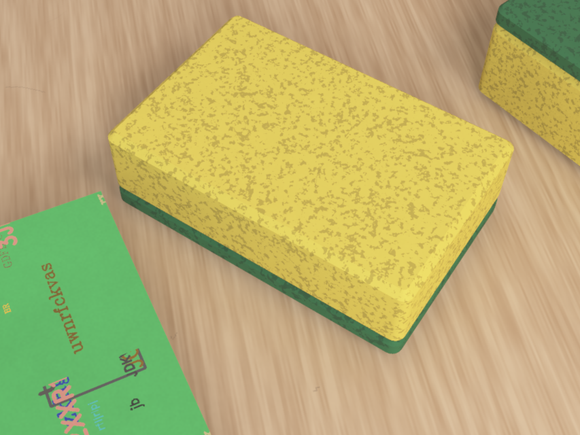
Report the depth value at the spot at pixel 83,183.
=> 26.5 centimeters.
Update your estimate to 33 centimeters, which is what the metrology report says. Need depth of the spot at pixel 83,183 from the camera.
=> 33 centimeters.
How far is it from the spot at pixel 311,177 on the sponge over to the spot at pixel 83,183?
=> 9.4 centimeters.
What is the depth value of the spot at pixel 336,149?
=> 29.4 centimeters.
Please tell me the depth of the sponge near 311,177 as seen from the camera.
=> 28.6 centimeters.
